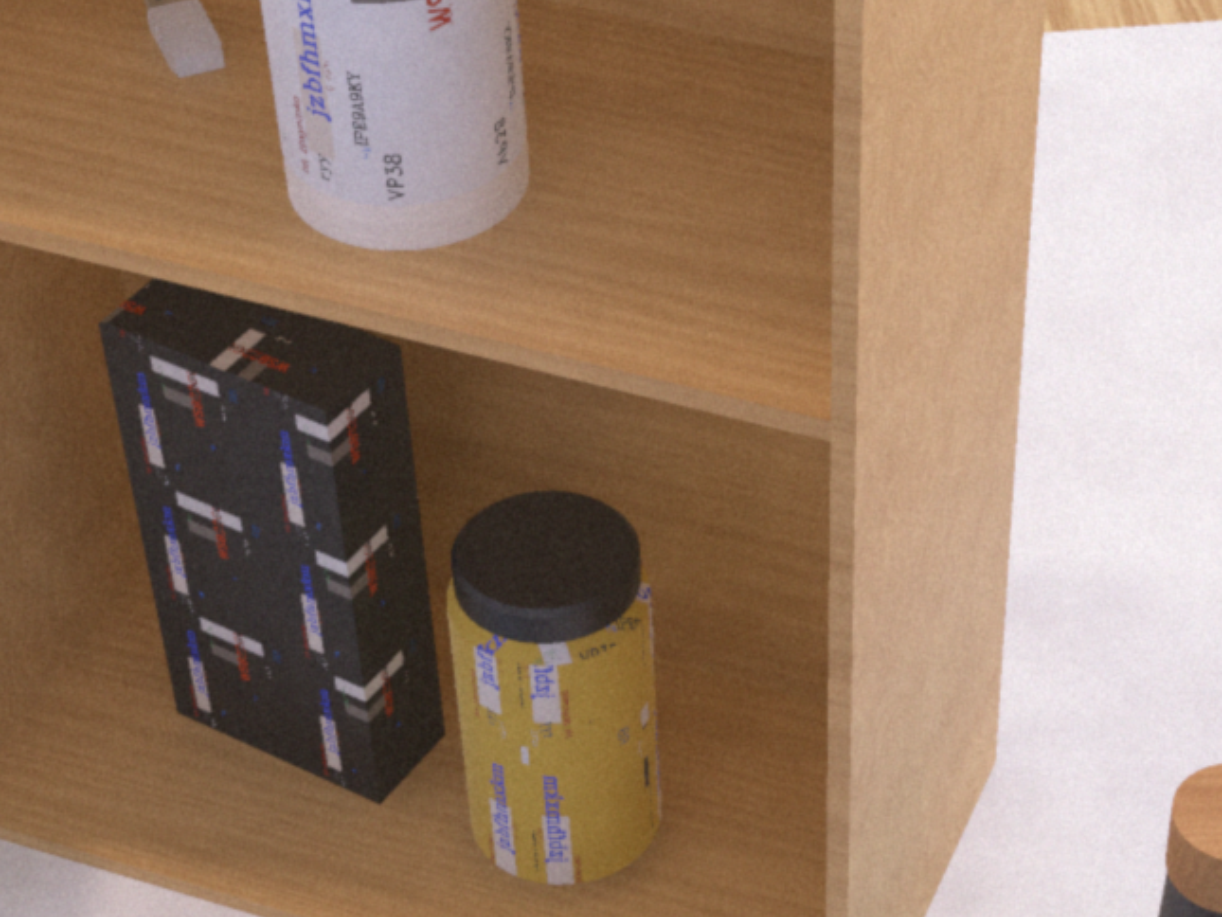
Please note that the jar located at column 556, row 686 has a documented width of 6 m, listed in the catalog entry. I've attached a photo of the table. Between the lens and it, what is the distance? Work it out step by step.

6 m can't be right, so I'll go by the picture.
True span ≈ 6.4 cm
Edge pixels: (457, 692), (654, 682)
Span in pixels = sqrt((654 - 457)^2 + (692 - 682)^2) = 197 px
Focal length ≈ 3080 px
Depth = focal length * true span / span in pixels = 3080 * 6.4 / 197 = 100.1 cm
